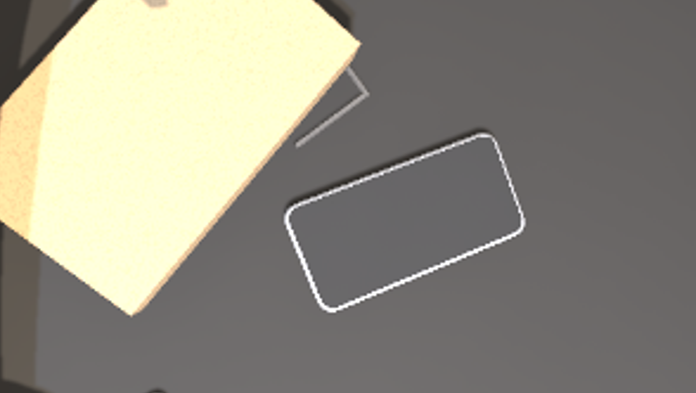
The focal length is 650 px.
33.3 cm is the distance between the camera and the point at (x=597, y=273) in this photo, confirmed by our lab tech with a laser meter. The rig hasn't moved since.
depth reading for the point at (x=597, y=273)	33.3 cm
